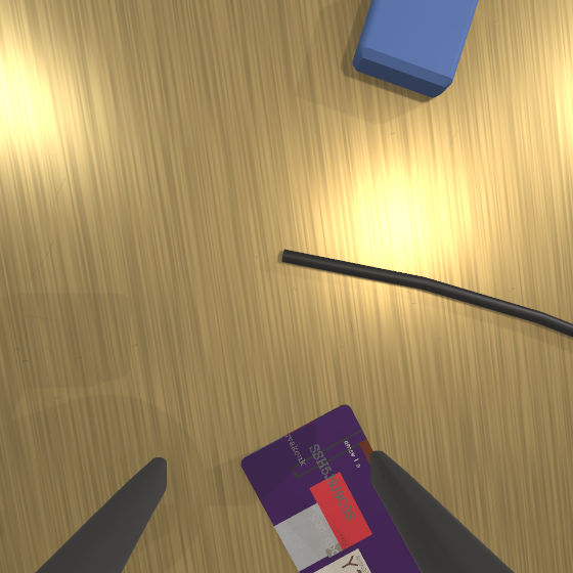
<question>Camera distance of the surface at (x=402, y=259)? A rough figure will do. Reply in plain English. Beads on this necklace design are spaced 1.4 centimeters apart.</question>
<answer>The surface at (x=402, y=259) sits about 16 centimeters away.</answer>
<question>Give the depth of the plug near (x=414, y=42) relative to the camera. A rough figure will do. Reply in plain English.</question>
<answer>Maybe 14 centimeters.</answer>
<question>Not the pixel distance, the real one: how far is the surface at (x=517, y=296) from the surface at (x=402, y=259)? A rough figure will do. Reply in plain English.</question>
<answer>Around 5 centimeters, point to point.</answer>
